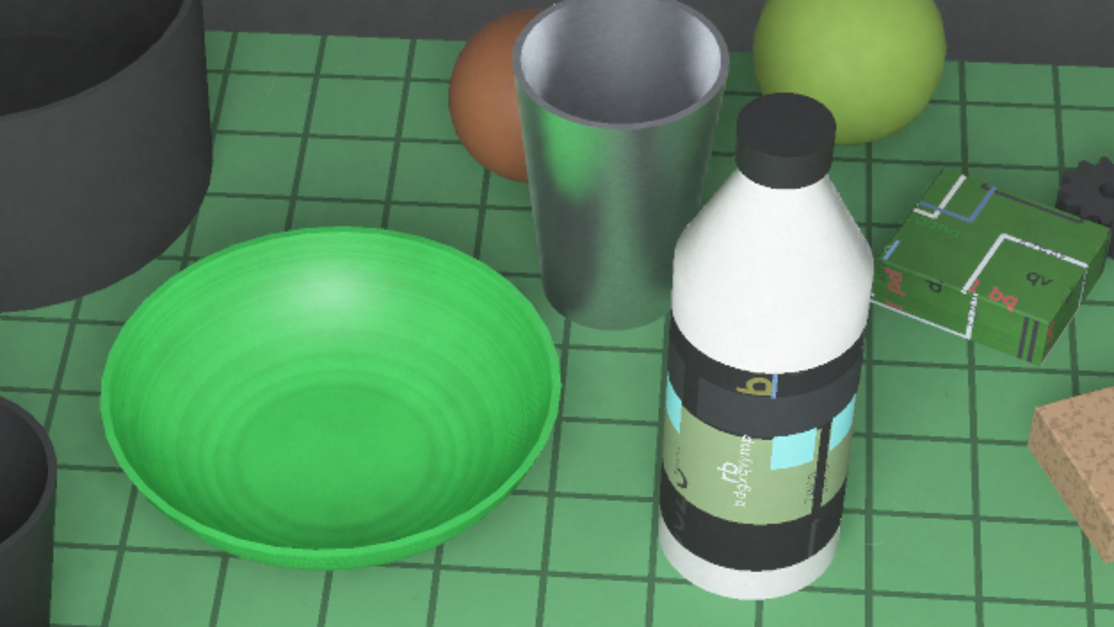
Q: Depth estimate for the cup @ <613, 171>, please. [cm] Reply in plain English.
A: Looks like 101 cm.
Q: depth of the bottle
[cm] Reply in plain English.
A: That's 90.6 cm.
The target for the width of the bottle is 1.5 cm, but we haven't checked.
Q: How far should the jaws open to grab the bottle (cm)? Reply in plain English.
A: 6.1 cm, roughly.
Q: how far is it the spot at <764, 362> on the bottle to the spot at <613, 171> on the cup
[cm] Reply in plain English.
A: It comes to 13.4 cm.
